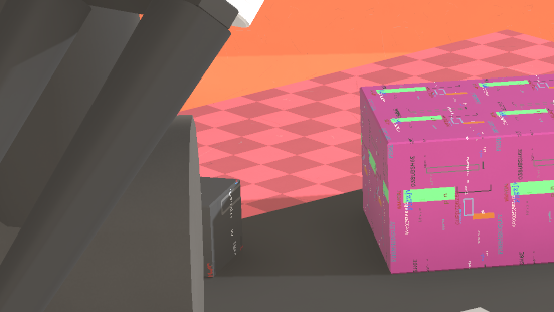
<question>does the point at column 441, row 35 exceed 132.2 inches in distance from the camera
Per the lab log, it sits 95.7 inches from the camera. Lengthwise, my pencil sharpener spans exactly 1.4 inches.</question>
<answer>no</answer>
